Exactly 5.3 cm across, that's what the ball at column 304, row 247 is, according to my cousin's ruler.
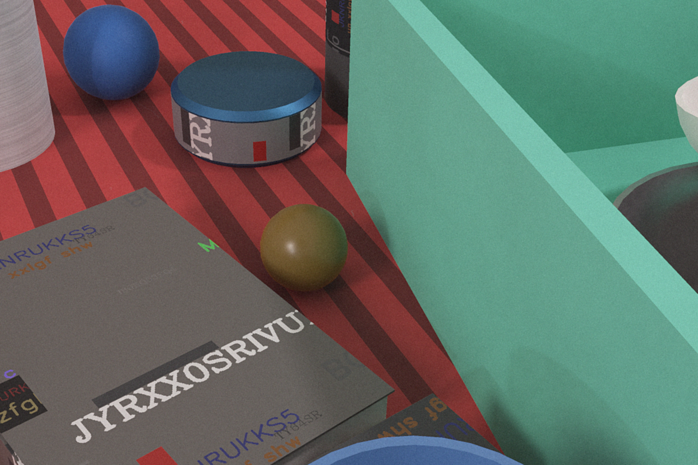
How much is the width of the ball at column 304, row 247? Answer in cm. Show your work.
True size = 5.3 cm (your figure)
So the width is 5.3 cm.
